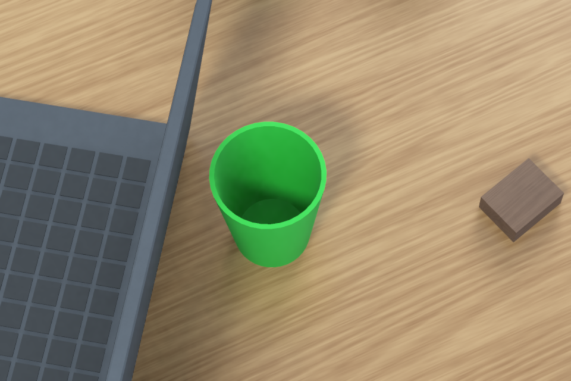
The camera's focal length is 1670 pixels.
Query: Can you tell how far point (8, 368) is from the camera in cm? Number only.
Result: 105.6
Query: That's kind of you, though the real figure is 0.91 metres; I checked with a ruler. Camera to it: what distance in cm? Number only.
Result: 91
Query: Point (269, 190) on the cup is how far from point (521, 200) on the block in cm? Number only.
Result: 14.2
